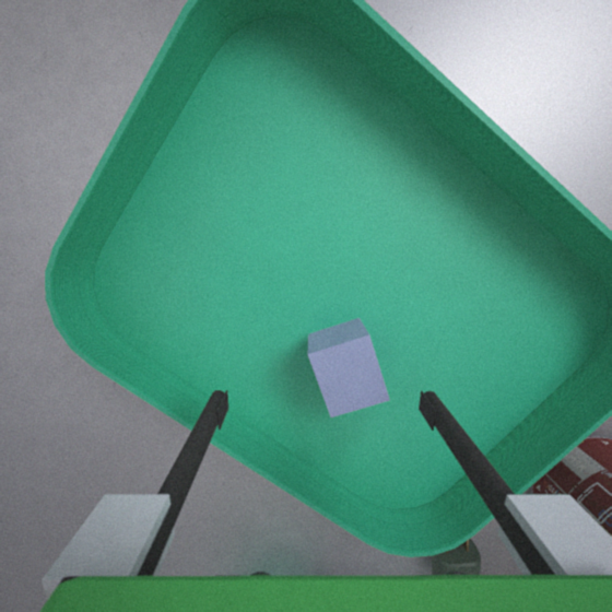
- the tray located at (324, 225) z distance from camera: 0.156 m
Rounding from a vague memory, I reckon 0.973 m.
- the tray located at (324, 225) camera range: 0.156 m
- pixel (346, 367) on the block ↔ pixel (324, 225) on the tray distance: 0.074 m
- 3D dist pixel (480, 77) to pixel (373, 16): 0.066 m
